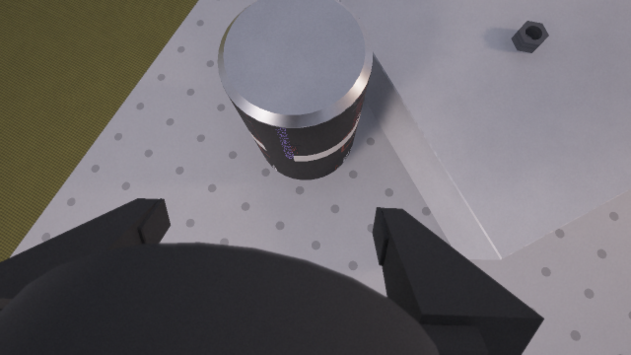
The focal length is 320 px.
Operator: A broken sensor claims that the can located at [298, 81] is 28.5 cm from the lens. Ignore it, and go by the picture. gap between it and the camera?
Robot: 14.3 cm
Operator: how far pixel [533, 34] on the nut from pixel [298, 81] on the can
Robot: 16.6 cm
